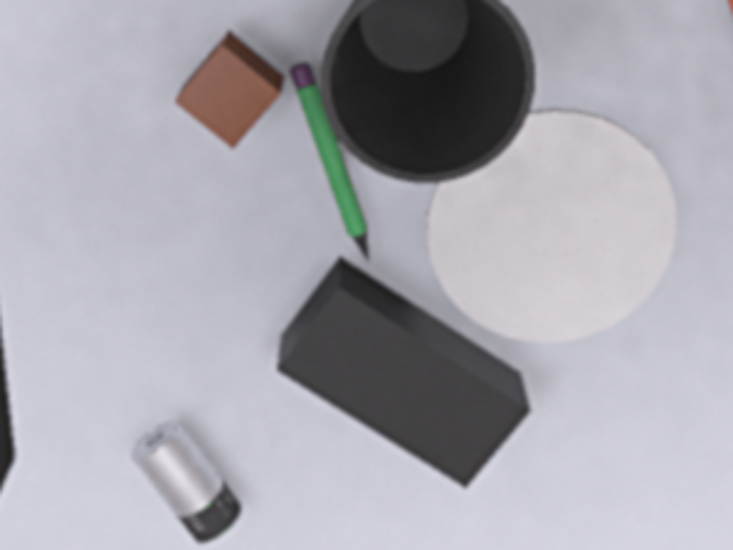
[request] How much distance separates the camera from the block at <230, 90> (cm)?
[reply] 47.9 centimeters
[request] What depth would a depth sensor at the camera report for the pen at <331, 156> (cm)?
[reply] 51.1 centimeters
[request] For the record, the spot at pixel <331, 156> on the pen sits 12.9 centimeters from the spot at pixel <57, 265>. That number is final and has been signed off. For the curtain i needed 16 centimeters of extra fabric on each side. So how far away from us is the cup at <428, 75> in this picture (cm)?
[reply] 49.6 centimeters
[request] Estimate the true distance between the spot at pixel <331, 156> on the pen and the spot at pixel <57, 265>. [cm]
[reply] 12.9 centimeters
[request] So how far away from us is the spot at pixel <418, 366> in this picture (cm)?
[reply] 51.9 centimeters
